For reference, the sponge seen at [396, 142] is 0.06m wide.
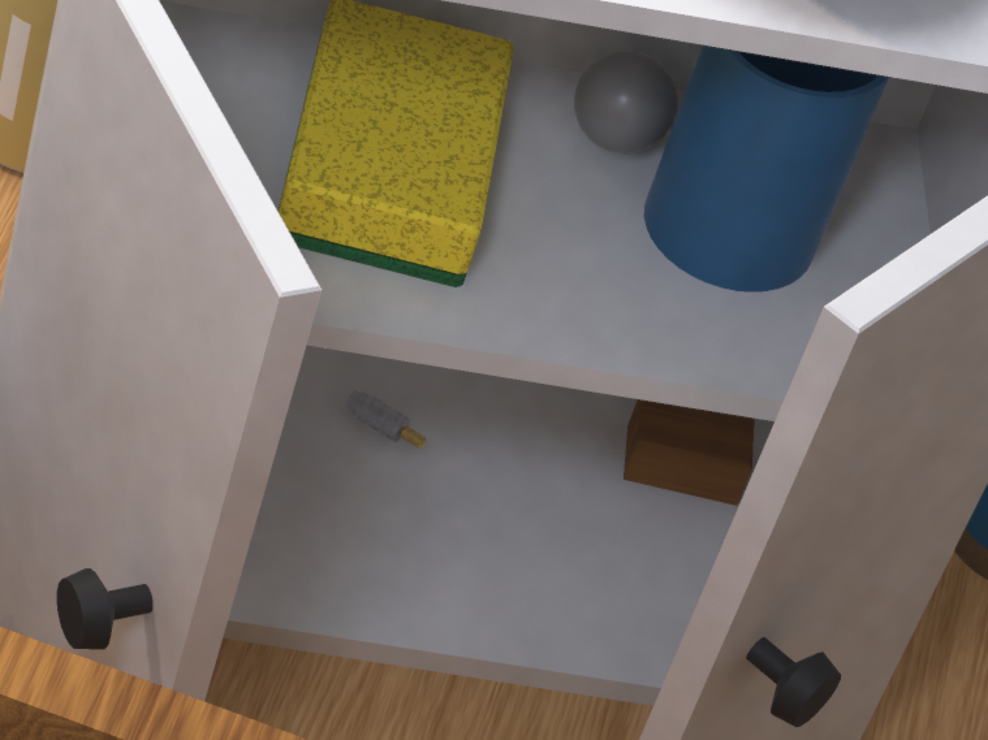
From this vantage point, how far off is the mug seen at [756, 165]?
1.09m.

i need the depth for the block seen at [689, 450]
1.24m.

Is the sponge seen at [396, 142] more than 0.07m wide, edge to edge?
No.

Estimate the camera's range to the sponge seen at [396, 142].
1.11m.

